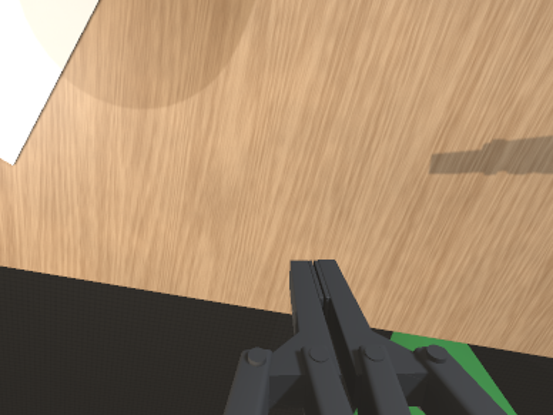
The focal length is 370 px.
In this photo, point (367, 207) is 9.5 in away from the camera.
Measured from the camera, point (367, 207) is 9.5 in away.
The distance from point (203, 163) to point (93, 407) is 71.2 in.
